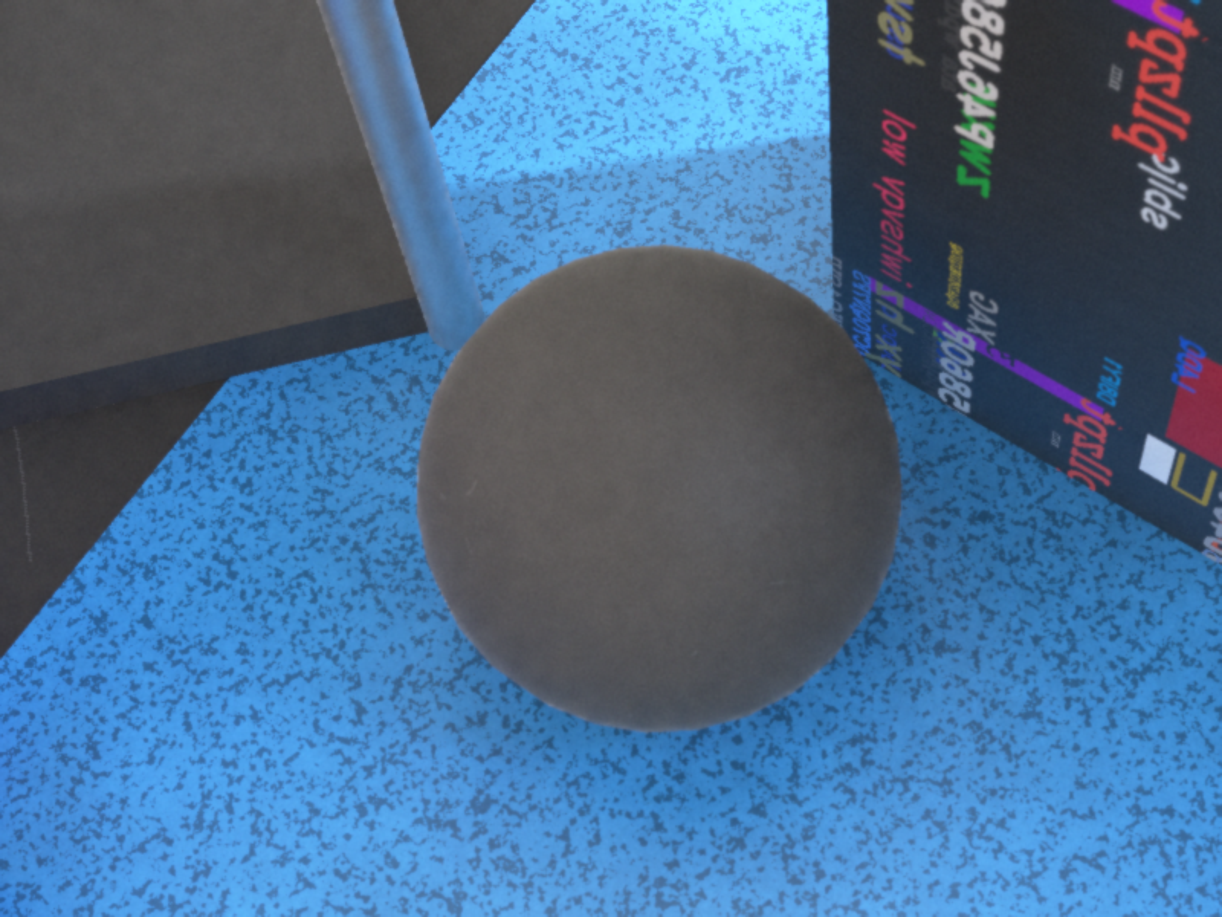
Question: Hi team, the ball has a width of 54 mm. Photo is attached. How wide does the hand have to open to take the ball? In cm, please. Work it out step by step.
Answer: Actual size = 5.4 cm (your figure)
Answer: 5.4 cm
